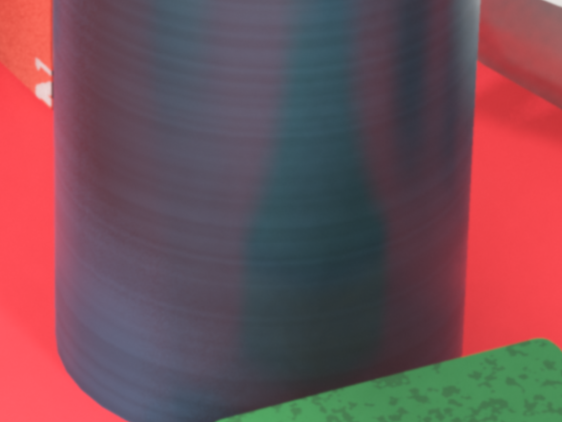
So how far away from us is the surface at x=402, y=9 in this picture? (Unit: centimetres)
77.2 cm.

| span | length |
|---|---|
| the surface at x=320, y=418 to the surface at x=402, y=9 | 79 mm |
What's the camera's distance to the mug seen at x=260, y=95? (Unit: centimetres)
84.8 cm.

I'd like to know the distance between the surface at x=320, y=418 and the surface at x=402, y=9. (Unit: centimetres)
7.9 cm.

